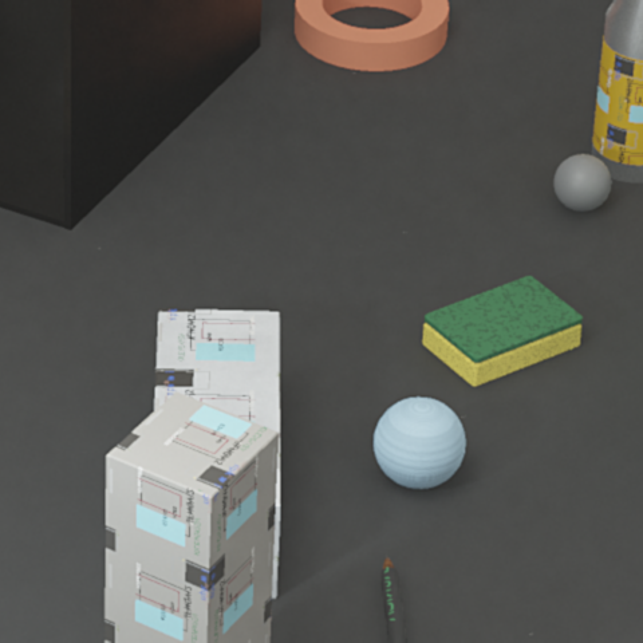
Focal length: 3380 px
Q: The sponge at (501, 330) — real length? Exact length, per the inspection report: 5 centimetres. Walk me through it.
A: Physical size = 5.0 cm (your figure)
So the length is 5.0 cm.
